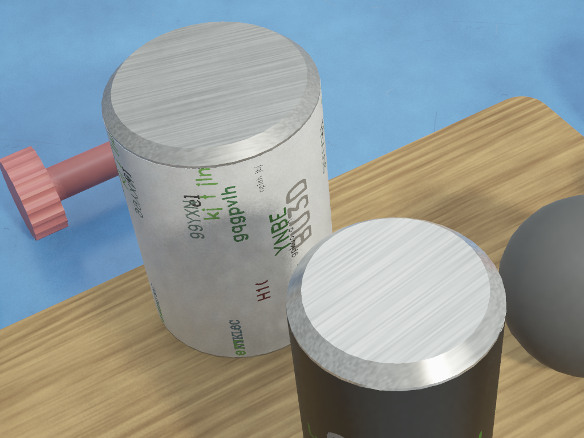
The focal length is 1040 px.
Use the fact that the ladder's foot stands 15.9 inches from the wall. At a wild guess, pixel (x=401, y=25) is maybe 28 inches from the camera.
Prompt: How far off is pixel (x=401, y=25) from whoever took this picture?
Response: 21.3 inches

